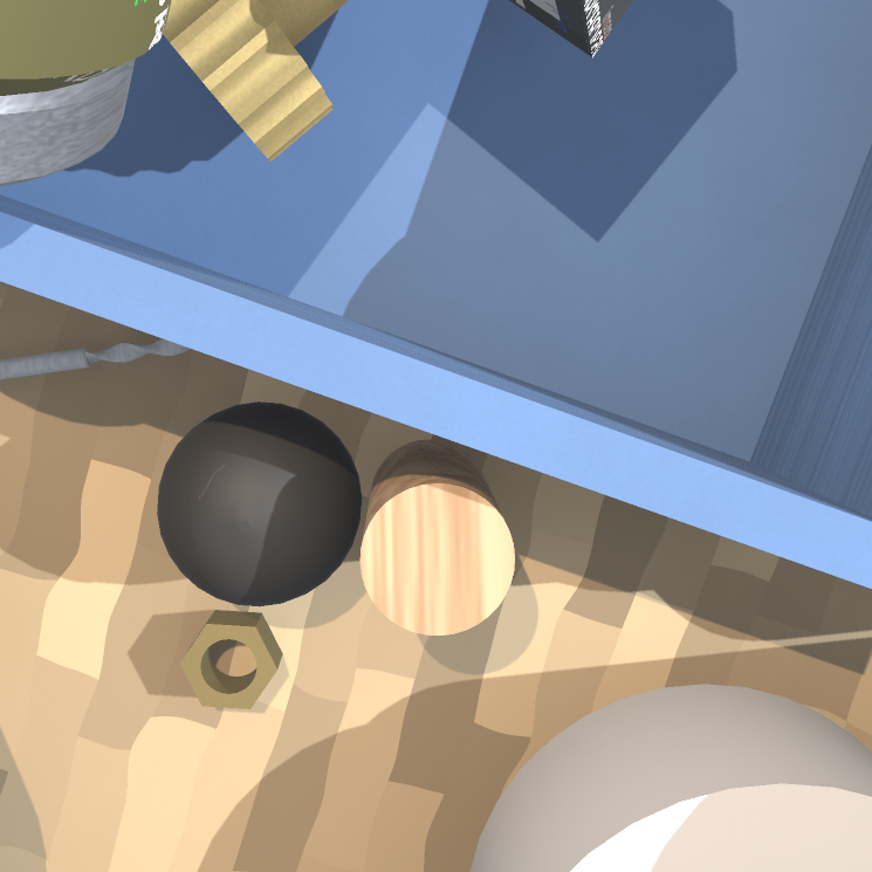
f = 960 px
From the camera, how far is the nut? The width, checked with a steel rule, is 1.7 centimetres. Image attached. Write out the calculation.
True span ≈ 1.7 cm (as stated)
Endpoints: (198, 637), (267, 683)
Span in pixels = √((267 − 198)² + (683 − 637)²) = 83 px
Distance = focal length × true span / span in pixels = 960 × 1.7 / 83 = 19.7 cm
